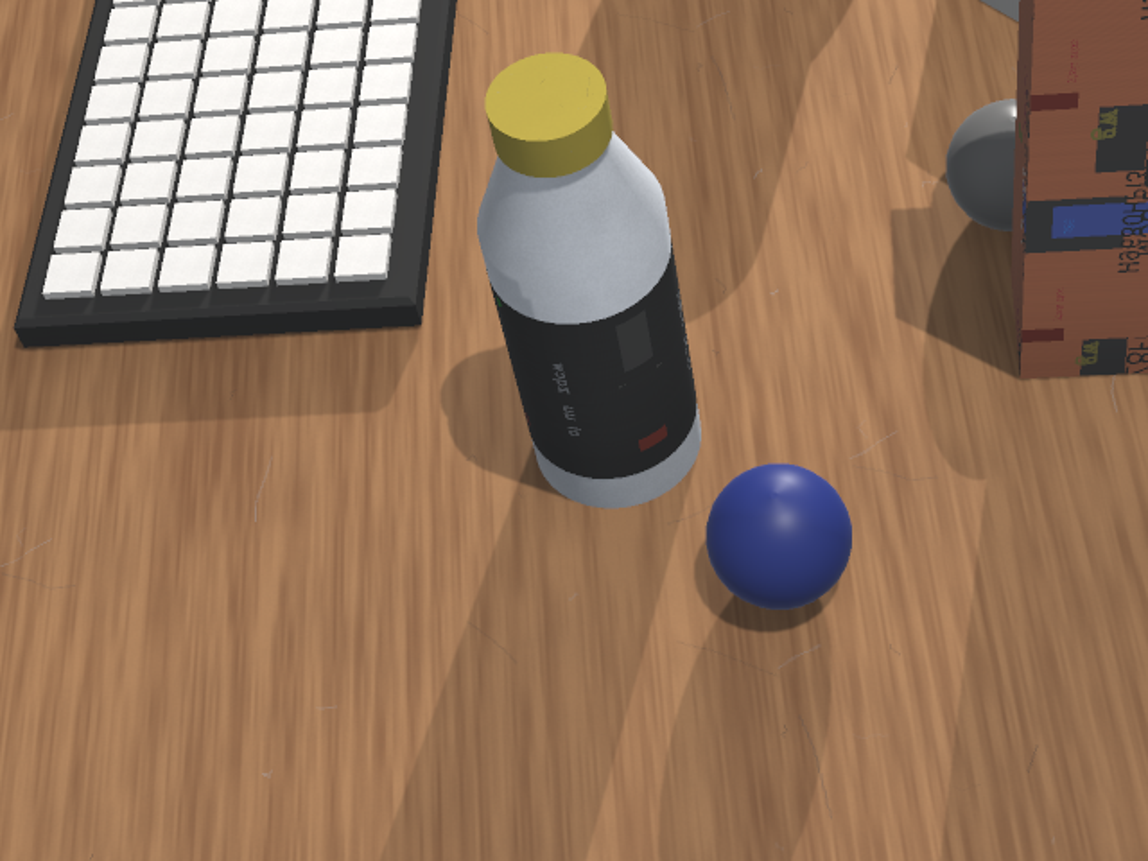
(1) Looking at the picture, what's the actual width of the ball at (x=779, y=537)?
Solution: 3.9 cm
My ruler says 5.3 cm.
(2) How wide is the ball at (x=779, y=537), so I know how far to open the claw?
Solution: 5.3 cm
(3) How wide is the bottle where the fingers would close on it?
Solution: 6.5 cm
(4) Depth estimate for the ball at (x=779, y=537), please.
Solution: 78.4 cm
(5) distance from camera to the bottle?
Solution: 75.5 cm
